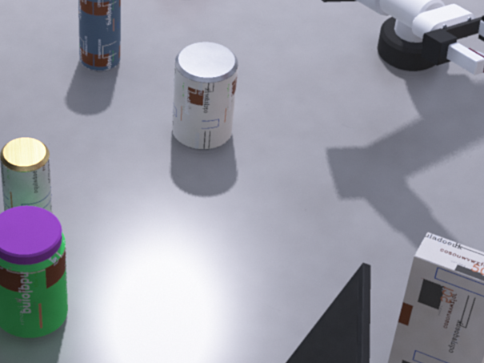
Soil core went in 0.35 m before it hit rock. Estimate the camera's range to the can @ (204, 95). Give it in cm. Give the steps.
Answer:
True span ≈ 12.5 cm
Opposite edges: (202, 149), (207, 43)
Apparent span = sqrt((207 - 202)^2 + (149 - 43)^2) = 106 px
Focal length ≈ 1350 px
Distance from the camera = focal length * true span / apparent span = 1350 * 12.5 / 106 = 159.2 cm
